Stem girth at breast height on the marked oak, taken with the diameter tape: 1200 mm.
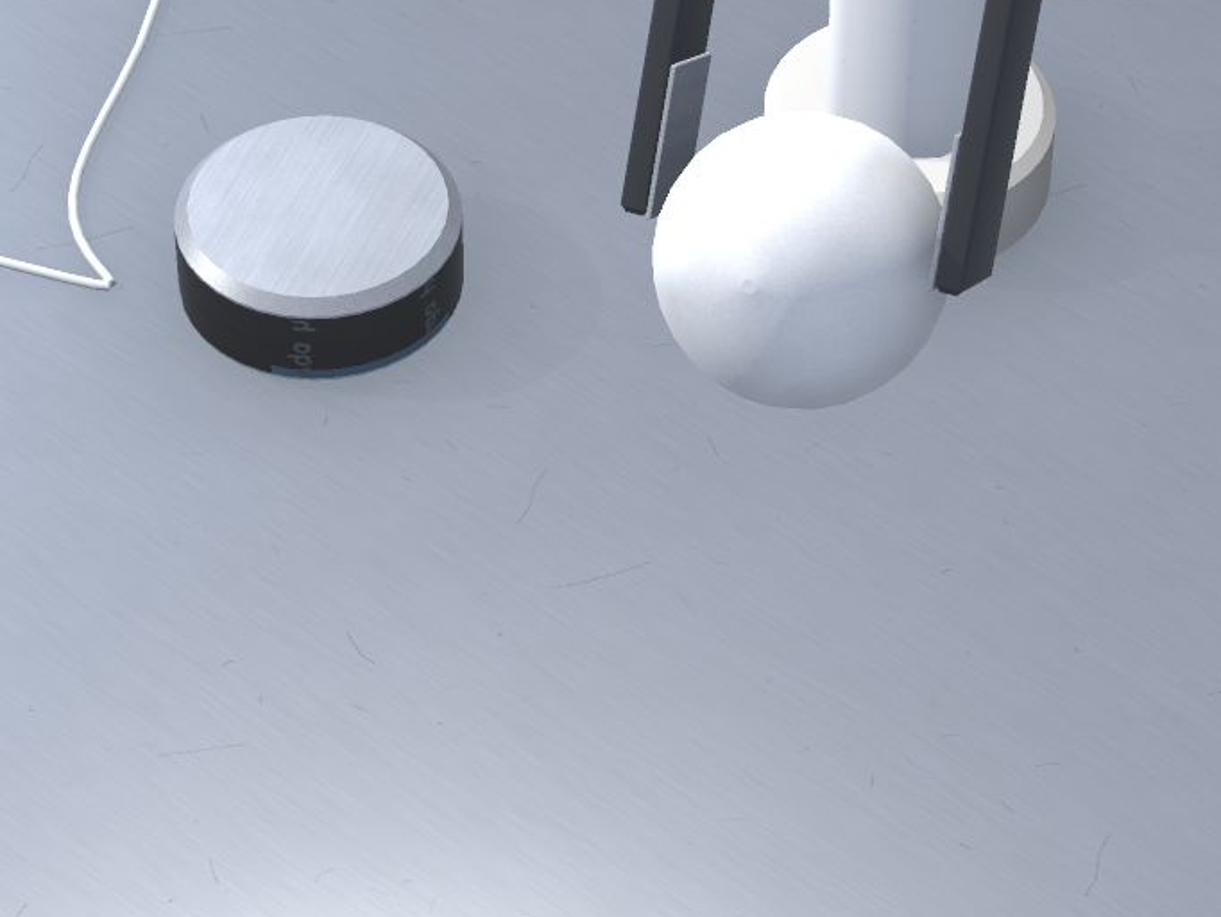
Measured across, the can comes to 84 mm.
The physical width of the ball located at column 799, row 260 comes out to 62 mm.
